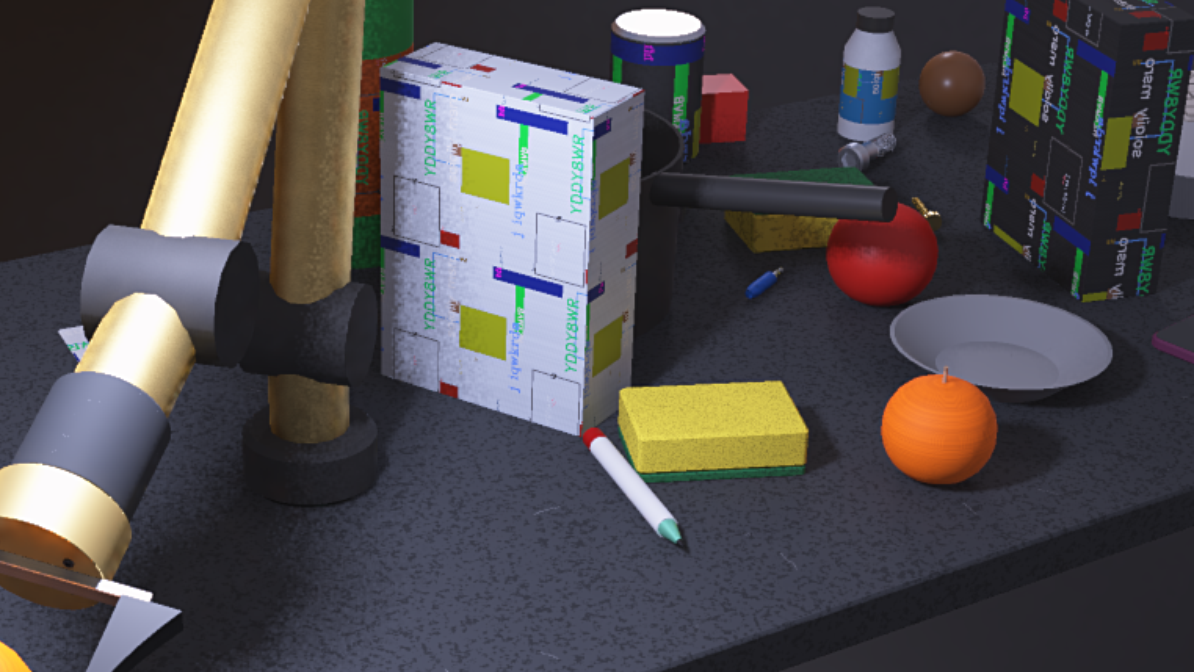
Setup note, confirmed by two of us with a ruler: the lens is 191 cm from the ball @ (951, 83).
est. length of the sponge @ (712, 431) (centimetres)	11
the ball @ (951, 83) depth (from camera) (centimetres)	191
